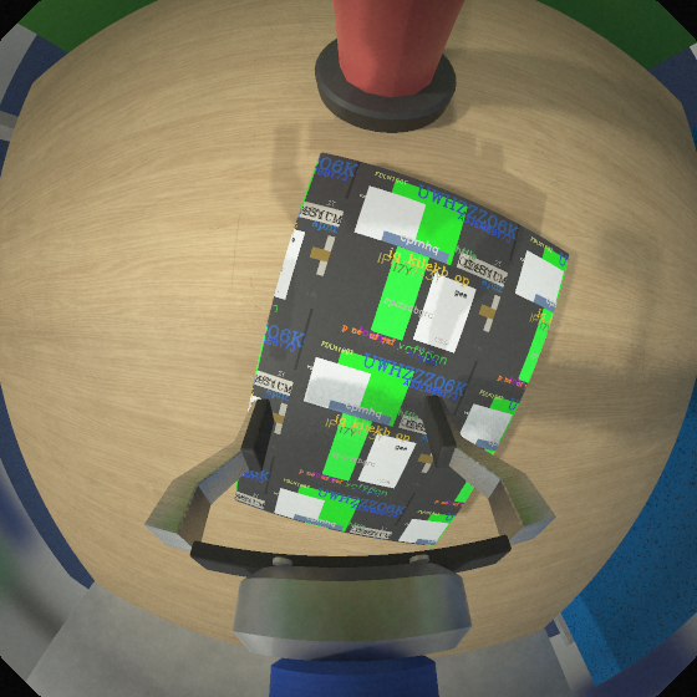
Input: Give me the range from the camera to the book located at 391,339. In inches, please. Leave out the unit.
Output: 5.5
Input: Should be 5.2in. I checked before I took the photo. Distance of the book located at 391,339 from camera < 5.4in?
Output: yes
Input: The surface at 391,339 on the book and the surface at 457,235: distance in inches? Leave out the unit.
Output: 2.3
